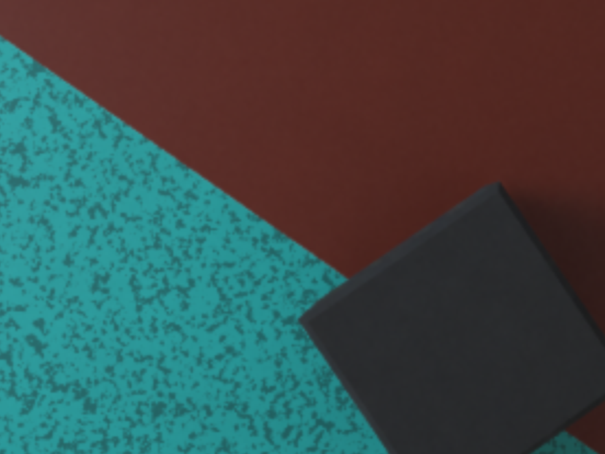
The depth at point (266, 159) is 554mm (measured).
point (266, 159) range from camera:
554mm.
